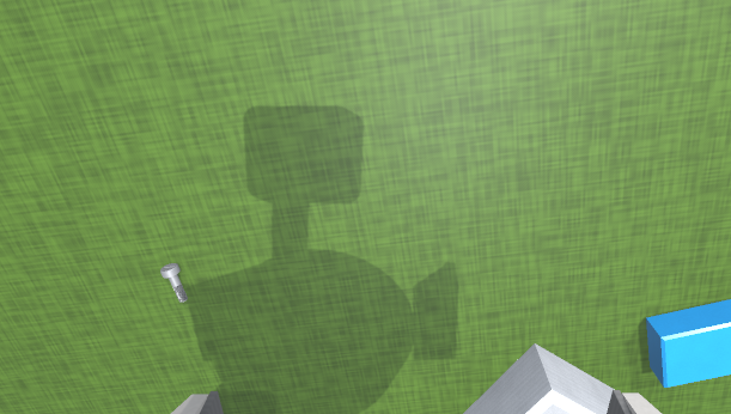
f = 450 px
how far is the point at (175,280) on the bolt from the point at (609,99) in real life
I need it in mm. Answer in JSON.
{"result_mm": 203}
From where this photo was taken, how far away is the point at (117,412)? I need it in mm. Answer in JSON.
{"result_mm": 264}
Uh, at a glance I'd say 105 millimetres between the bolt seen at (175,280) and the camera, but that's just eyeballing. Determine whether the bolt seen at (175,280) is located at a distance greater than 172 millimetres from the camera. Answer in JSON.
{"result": true}
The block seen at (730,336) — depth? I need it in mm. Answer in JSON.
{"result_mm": 192}
